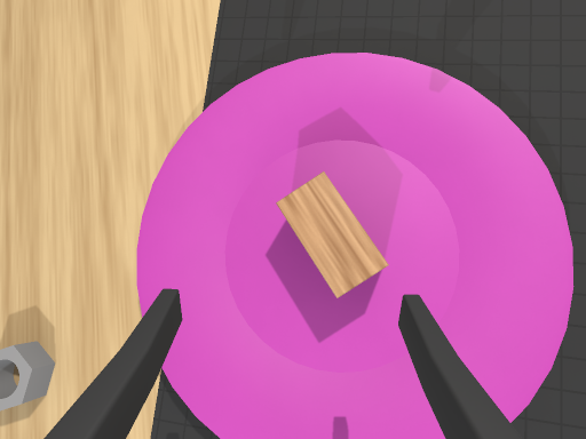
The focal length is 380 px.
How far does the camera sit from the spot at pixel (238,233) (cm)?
Estimated at 21.6 cm.
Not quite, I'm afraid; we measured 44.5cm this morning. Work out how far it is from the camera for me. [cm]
That's given as 44.5 cm.
